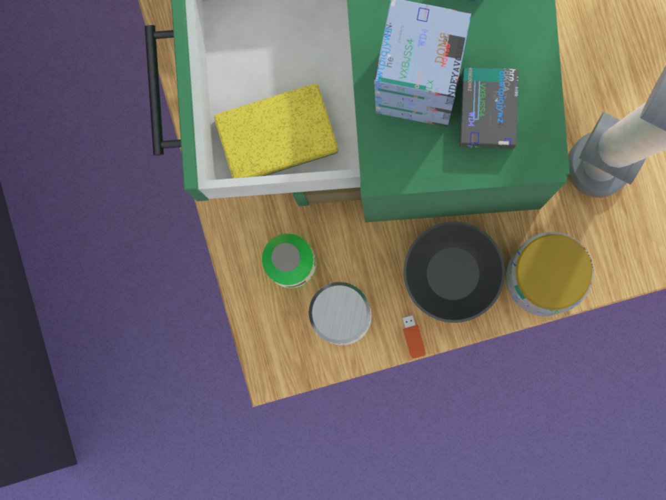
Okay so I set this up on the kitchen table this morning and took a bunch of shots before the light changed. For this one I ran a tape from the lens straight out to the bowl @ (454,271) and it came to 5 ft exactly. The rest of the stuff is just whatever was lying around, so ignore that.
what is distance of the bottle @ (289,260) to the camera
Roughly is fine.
5 ft

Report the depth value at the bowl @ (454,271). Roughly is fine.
5 ft

